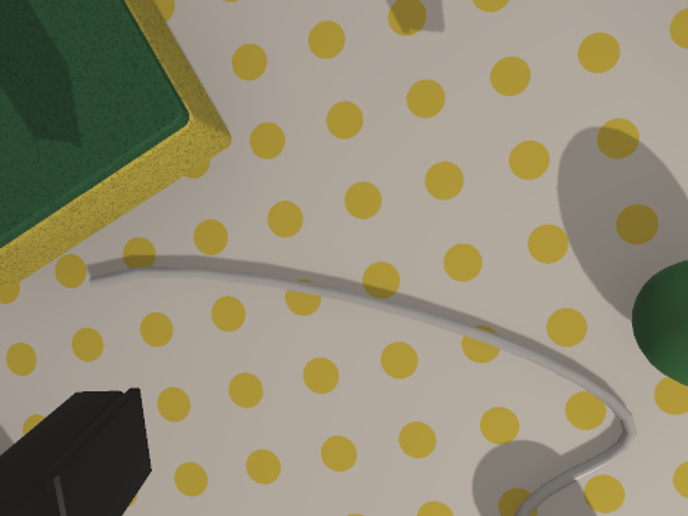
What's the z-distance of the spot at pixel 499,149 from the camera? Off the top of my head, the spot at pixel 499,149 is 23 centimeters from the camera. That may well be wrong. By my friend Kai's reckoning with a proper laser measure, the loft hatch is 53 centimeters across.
~17.2 centimeters.
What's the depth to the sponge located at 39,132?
~15.4 centimeters.
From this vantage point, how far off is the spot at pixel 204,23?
~18.7 centimeters.
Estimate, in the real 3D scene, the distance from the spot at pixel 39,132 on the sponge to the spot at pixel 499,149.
~15 centimeters.
